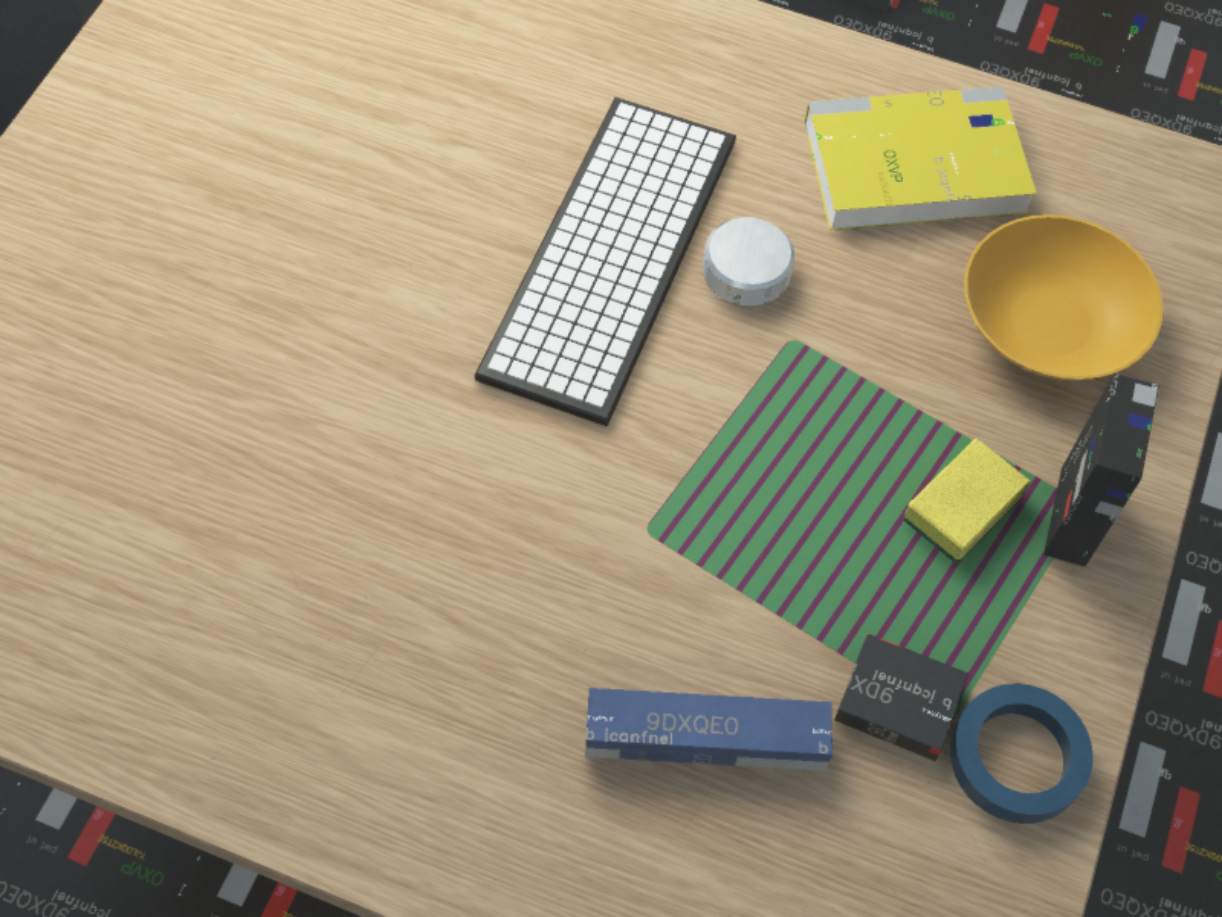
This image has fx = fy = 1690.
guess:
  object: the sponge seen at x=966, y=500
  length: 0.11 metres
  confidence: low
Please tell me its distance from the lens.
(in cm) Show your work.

Actual size ≈ 9.9 cm
Edge pixels: (927, 538), (1004, 462)
Size in pixels = √((1004 − 927)² + (538 − 462)²) = 108 px
Distance = focal length × actual size / size in pixels = 1690 × 9.9 / 108 = 154.9 cm
